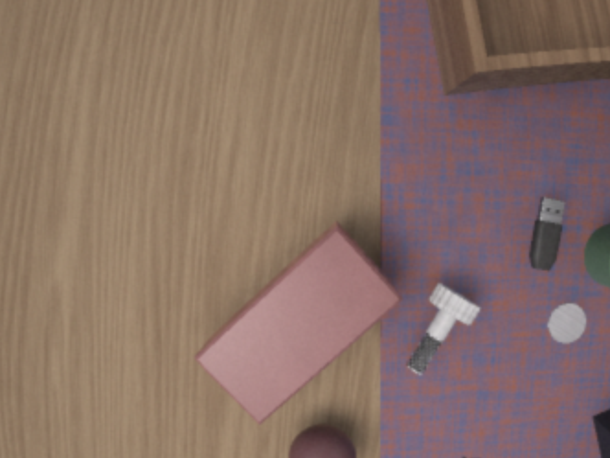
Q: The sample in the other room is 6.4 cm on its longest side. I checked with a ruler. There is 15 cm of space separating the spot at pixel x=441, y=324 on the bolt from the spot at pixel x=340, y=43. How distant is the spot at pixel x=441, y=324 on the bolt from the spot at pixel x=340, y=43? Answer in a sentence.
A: The answer is 15 cm.
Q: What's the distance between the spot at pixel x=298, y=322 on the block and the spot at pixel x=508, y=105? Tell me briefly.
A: 15.2 cm
